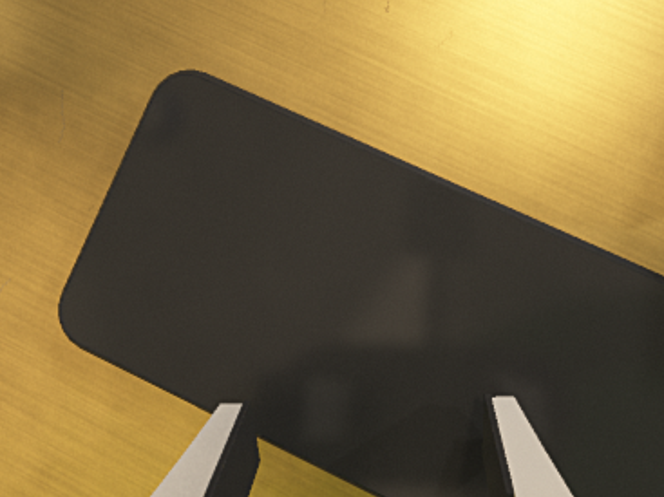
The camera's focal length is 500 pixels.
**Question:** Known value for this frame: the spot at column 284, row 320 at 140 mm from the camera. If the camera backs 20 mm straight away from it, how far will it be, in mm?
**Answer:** 160

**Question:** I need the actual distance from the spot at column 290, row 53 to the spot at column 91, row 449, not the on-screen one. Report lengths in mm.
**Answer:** 130

